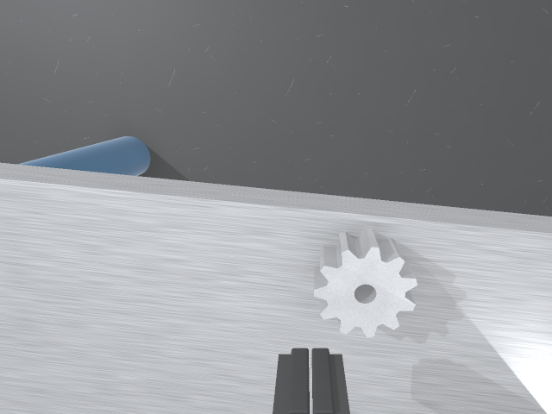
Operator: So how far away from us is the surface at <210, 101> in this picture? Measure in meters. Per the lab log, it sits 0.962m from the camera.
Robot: 0.962m.
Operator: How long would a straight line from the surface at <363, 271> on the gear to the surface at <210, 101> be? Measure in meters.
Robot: Approximately 0.867m.
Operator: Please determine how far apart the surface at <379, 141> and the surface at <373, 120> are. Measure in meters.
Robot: Approximately 0.057m.
